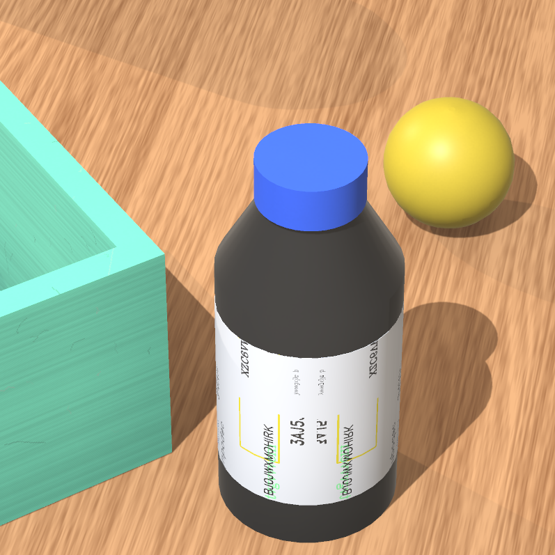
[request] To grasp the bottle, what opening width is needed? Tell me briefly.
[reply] Around 2 inches across.
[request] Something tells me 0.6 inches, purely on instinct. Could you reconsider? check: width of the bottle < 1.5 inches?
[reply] No.
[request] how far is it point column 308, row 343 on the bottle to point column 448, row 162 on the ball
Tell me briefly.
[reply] They're about 5.8 inches apart.
